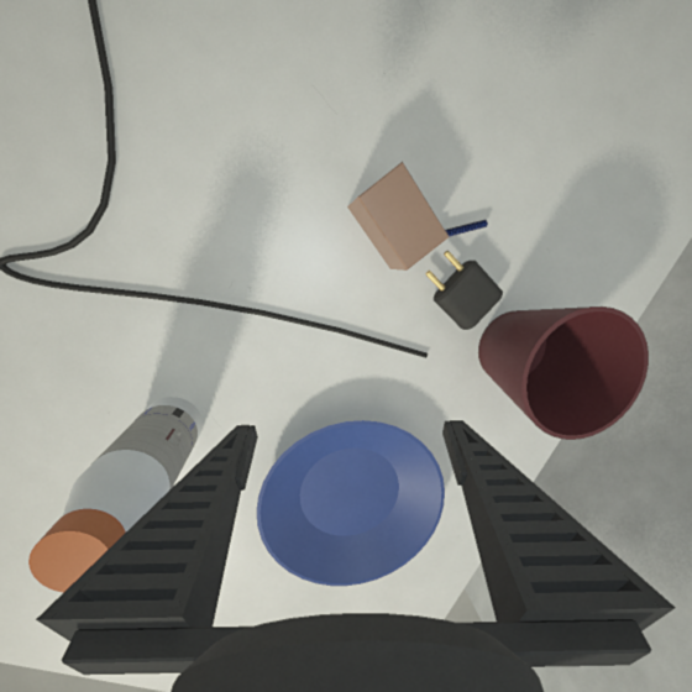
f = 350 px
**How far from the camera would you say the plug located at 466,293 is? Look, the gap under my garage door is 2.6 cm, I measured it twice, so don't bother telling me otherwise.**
24.8 cm.

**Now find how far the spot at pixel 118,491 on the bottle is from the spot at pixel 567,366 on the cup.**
29.9 cm.

